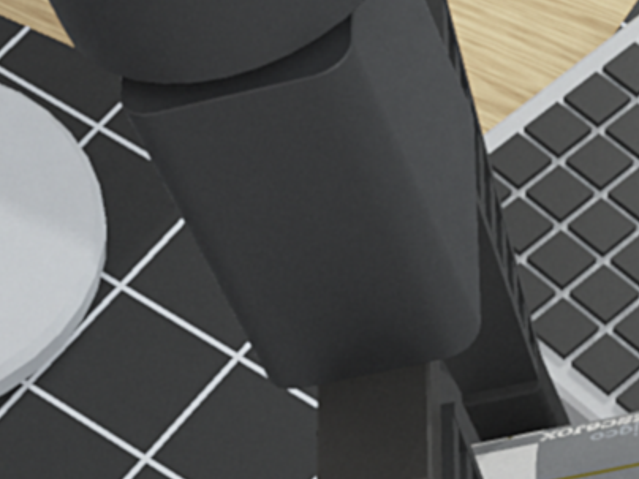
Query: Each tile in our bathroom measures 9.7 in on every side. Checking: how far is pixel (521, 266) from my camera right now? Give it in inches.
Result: 38.6 in.
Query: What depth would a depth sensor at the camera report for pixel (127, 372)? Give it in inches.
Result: 38.5 in.
